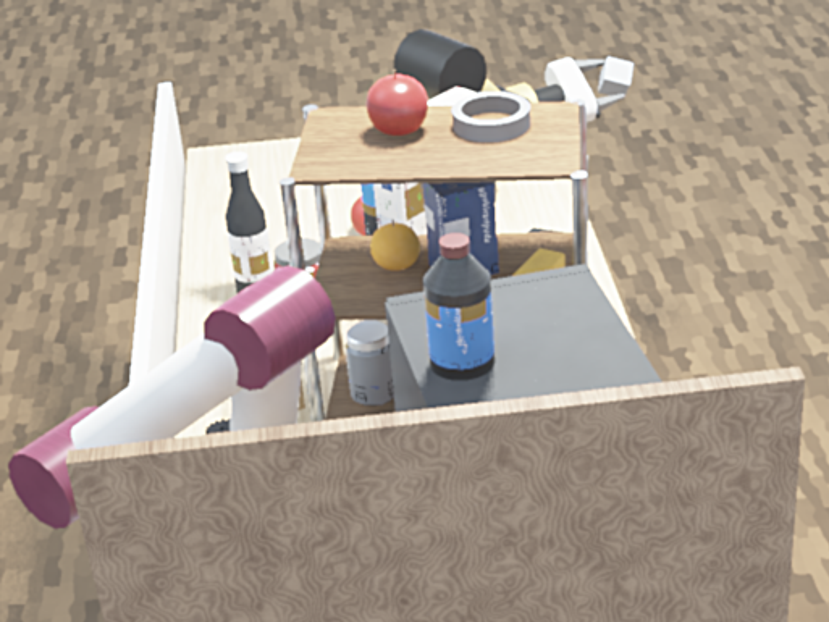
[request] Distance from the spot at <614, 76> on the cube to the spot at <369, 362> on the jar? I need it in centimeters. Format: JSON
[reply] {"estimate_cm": 92}
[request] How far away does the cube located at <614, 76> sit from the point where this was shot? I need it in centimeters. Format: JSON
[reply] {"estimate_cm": 283}
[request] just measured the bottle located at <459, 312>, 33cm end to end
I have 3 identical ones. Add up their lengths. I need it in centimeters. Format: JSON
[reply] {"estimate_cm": 99}
